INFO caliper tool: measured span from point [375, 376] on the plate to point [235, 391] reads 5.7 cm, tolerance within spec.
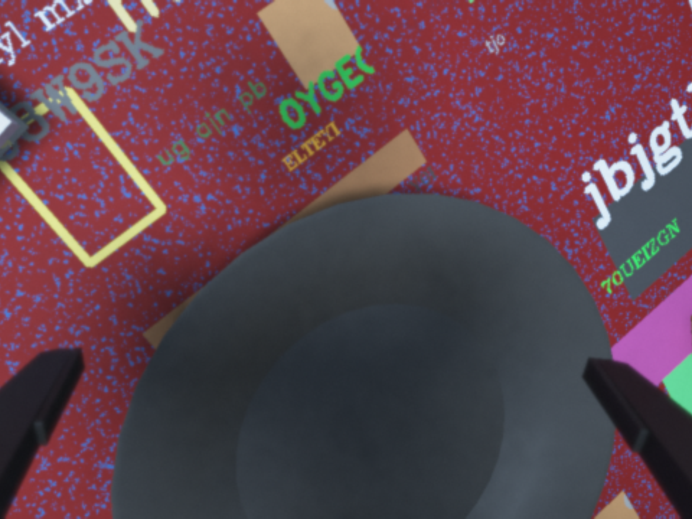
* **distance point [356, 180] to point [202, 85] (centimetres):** 6.5
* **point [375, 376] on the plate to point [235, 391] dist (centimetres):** 5.7
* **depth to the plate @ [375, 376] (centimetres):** 23.4
